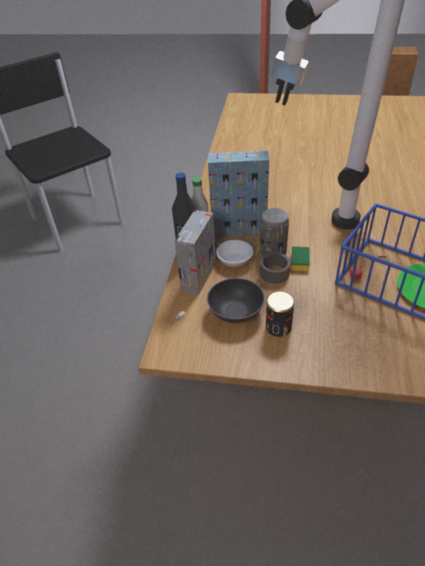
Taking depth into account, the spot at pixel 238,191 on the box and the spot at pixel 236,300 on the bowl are 0.4 m apart.
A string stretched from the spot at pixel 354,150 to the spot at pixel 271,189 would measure 0.4 m.
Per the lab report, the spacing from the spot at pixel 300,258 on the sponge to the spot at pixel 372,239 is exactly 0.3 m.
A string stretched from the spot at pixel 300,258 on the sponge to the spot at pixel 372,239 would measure 0.3 m.
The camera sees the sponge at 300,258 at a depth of 1.7 m.
